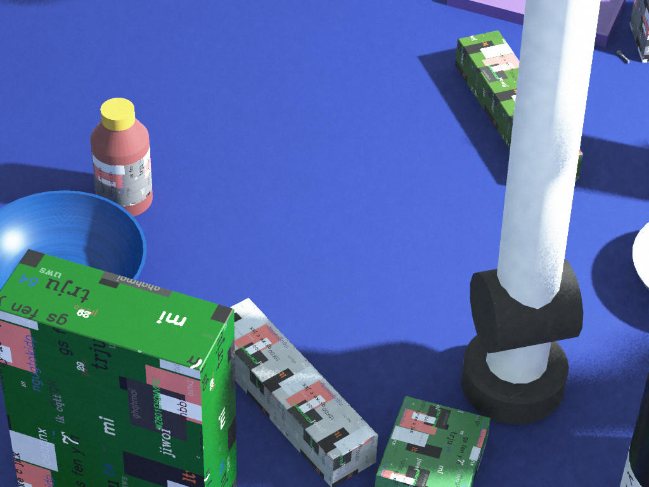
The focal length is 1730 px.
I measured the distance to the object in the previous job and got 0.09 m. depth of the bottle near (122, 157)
approx. 1.55 m
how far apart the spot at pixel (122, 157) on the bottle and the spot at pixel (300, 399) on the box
approx. 0.3 m
